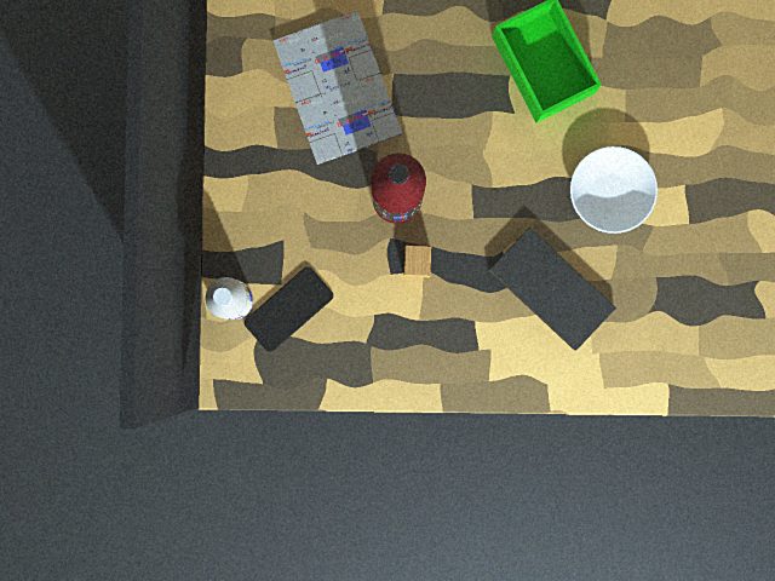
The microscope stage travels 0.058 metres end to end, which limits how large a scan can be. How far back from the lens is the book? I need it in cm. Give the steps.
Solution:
Physical size ≈ 23.2 cm
Endpoints: (315, 26), (359, 148)
Apparent size = √((359 − 315)² + (148 − 26)²) = 130 px
Focal length ≈ 1170 px
Distance = focal length × physical size ÷ apparent size = 1170 × 23.2 ÷ 130 = 208.8 cm
